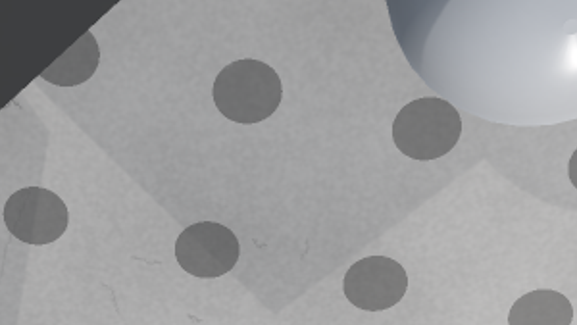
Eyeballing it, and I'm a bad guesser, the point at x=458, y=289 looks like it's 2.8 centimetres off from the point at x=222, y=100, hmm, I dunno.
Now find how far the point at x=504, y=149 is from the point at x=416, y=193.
1.1 centimetres

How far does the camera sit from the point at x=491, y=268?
14.3 centimetres

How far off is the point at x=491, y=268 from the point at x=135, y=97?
4.6 centimetres

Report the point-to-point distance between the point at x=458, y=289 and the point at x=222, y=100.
3.6 centimetres

